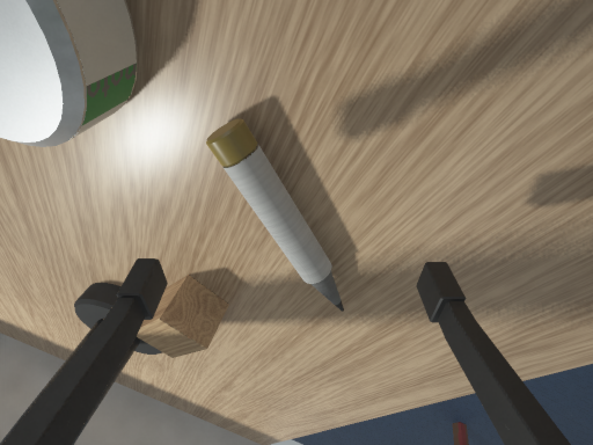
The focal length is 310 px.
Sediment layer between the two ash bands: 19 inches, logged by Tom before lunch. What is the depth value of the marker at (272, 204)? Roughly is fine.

~5 inches

